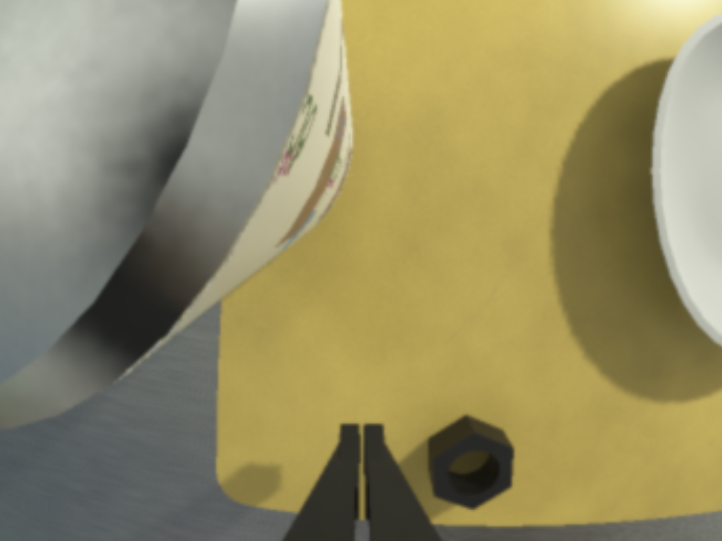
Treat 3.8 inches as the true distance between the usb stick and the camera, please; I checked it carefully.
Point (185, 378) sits 6.1 inches from the camera.
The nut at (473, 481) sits 6 inches from the camera.
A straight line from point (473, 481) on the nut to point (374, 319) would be 2.5 inches long.
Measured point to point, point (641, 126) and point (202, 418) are 6.9 inches apart.
